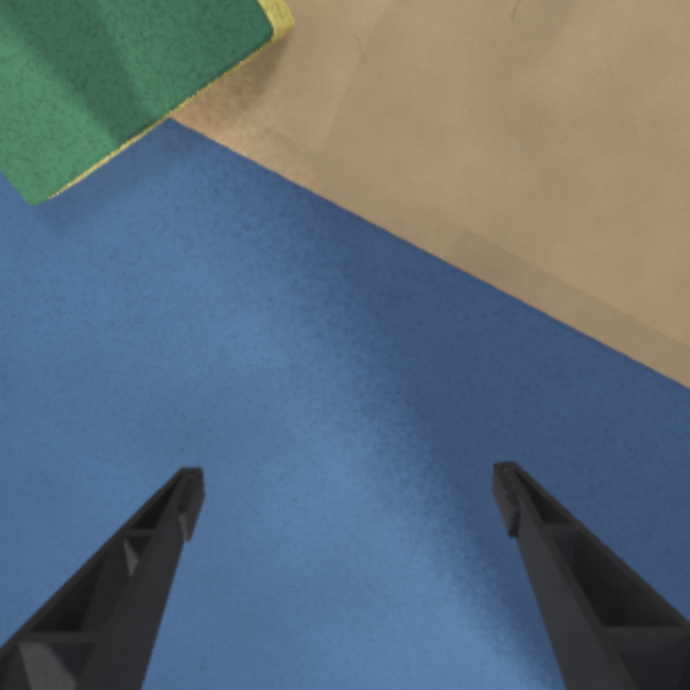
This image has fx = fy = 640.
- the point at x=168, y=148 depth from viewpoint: 23.1 cm
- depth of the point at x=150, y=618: 11.1 cm
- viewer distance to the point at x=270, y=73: 20.7 cm
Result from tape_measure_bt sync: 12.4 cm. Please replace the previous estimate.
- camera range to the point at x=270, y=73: 12.4 cm
